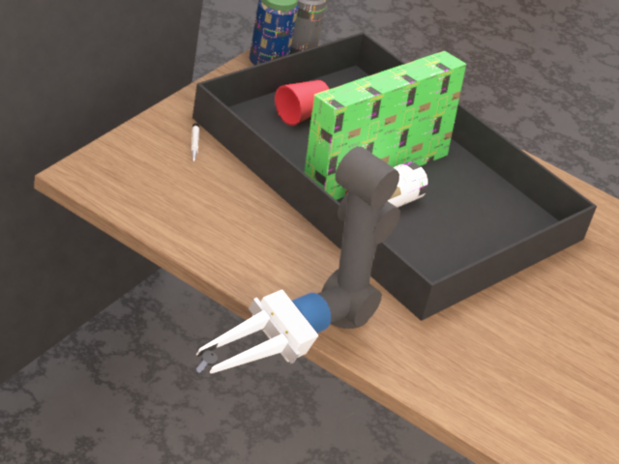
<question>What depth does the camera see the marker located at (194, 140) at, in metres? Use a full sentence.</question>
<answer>The range from the camera to the marker located at (194, 140) is 2.28m.</answer>
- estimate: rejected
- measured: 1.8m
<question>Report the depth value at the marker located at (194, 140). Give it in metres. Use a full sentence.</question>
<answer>Relative to the camera, the marker located at (194, 140) sits at a depth of 1.8m.</answer>
